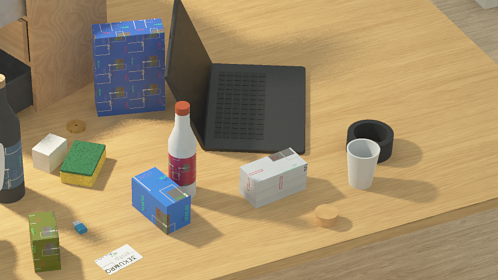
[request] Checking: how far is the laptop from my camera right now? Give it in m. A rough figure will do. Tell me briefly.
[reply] 3.5 meters, roughly.
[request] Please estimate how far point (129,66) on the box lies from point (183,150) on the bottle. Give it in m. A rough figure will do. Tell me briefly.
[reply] The distance is about 0.3 meters.
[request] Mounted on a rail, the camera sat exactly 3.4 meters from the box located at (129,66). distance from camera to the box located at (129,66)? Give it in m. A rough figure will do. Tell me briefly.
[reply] That's 3.4 meters.
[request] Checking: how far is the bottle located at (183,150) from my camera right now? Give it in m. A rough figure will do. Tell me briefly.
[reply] The depth is 3.2 meters.
